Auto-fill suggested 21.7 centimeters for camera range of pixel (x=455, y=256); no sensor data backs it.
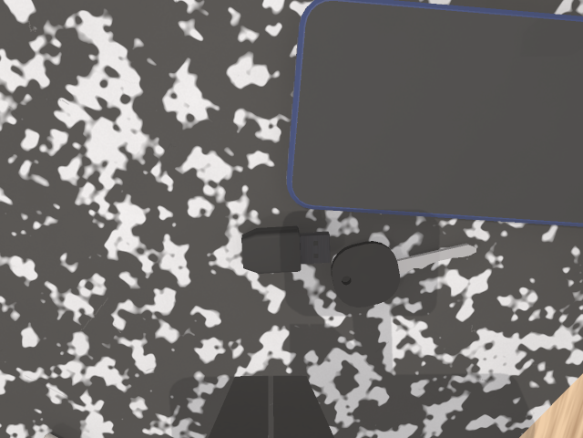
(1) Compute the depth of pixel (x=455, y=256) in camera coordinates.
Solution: 21.8 centimeters.
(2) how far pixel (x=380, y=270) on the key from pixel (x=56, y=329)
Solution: 13.9 centimeters.
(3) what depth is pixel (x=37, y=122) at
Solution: 19.5 centimeters.
